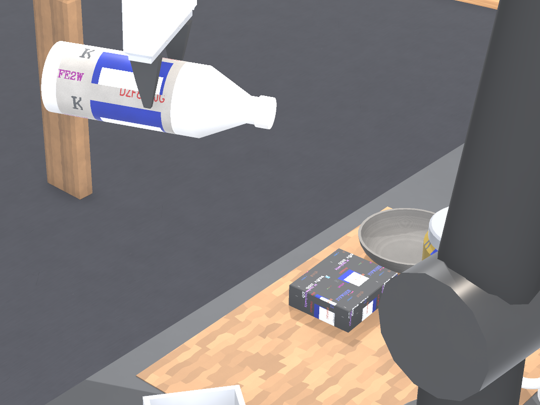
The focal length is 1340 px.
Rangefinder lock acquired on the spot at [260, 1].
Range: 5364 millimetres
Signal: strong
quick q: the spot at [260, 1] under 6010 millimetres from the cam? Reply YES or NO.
YES
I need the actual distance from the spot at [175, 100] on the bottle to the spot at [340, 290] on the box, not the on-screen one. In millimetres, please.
356 millimetres
